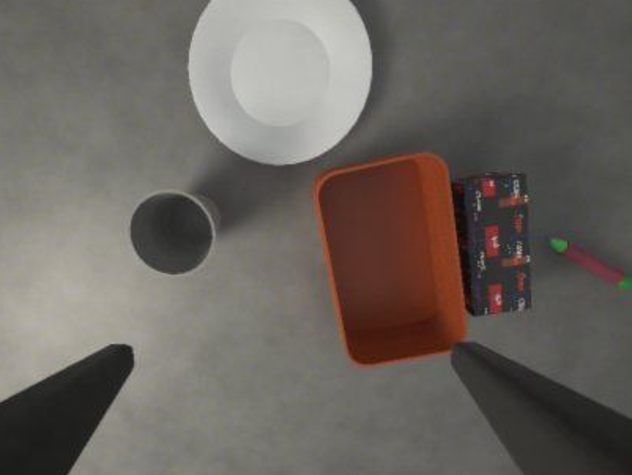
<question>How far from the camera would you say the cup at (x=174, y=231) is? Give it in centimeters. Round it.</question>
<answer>around 44 centimeters</answer>
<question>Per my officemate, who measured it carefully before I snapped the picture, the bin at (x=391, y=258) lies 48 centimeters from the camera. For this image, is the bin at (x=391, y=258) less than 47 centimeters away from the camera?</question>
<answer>no</answer>
